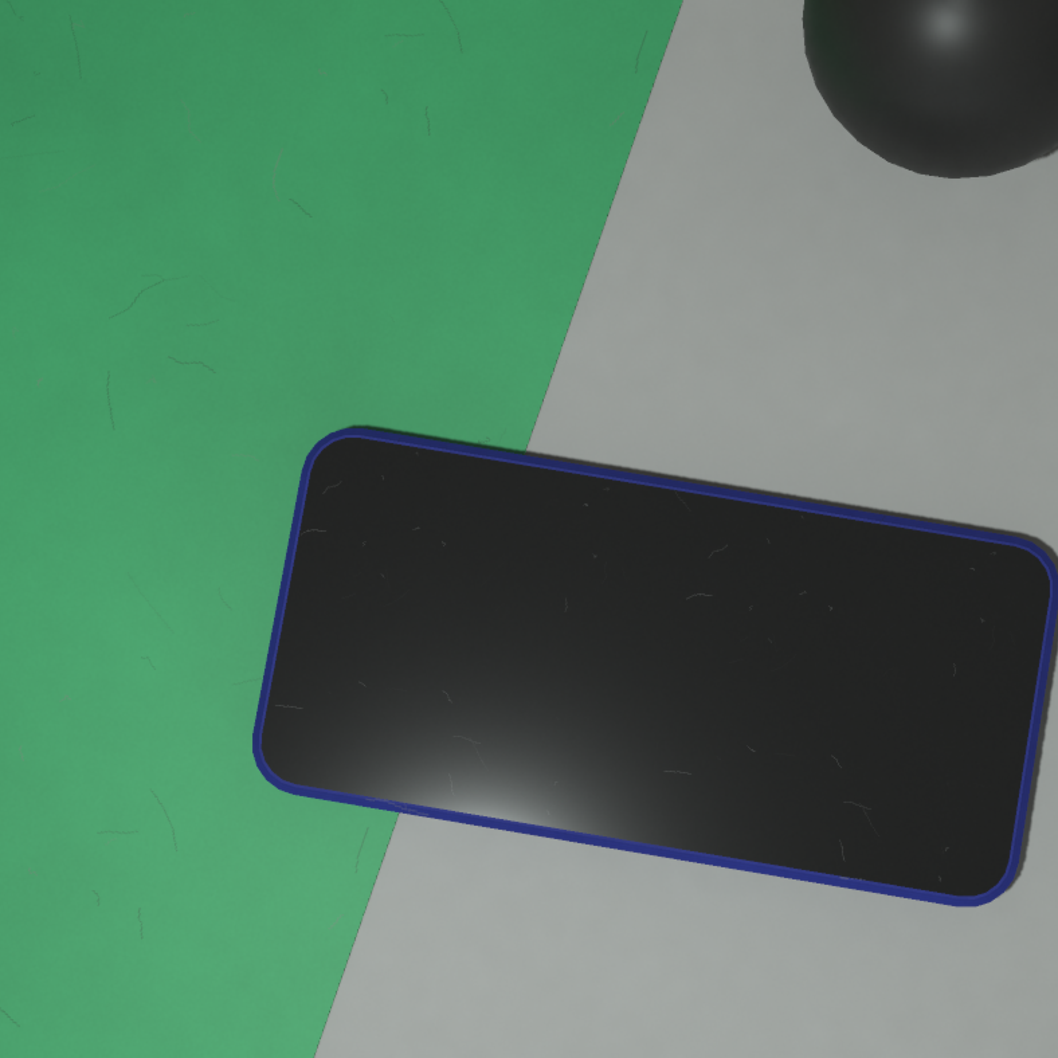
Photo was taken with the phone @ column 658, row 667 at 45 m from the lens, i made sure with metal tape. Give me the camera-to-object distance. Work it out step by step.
45 m can't be right, so I'll go by the picture.
Real size ≈ 14.1 cm
Edges: (277, 603), (1038, 730)
Size in the image = √((1038 − 277)² + (730 − 603)²) = 772 px
Focal length ≈ 2470 px
Distance from the camera = focal length × real size / size in the image = 2470 × 14.1 / 772 = 45.1 cm
